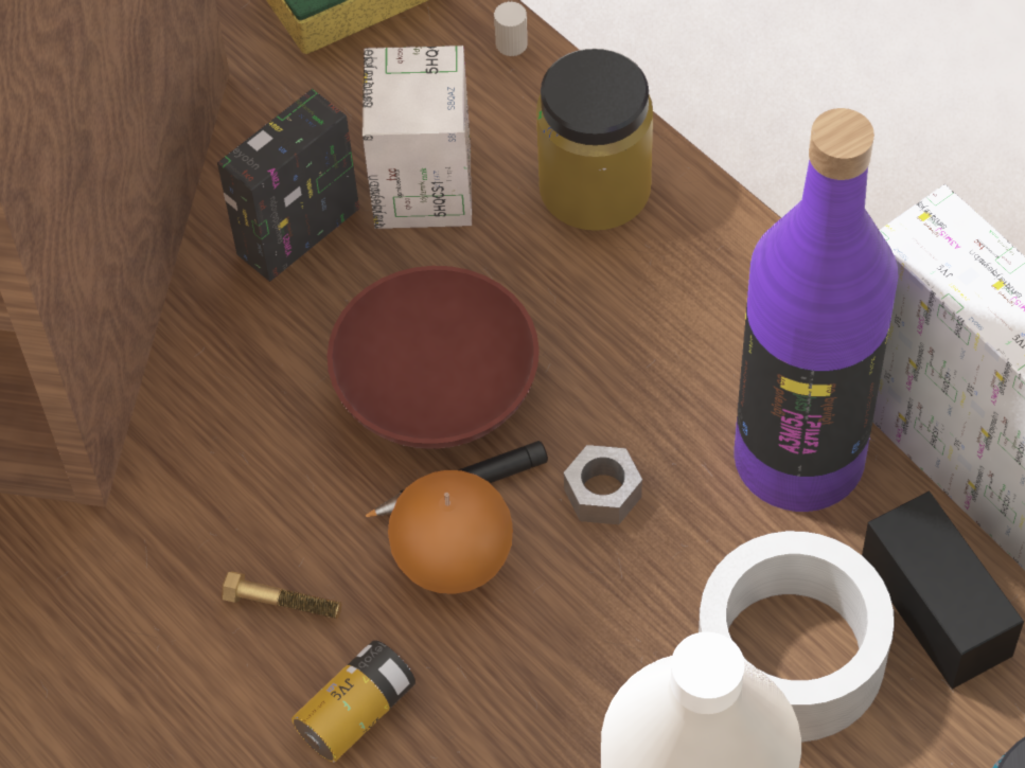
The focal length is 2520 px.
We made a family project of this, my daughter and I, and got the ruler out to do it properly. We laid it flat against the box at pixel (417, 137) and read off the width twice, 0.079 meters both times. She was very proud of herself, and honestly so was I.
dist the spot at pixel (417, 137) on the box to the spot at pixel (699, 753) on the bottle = 0.683 meters
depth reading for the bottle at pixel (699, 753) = 1.388 meters
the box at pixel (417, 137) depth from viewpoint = 1.903 meters
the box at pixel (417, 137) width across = 0.079 meters
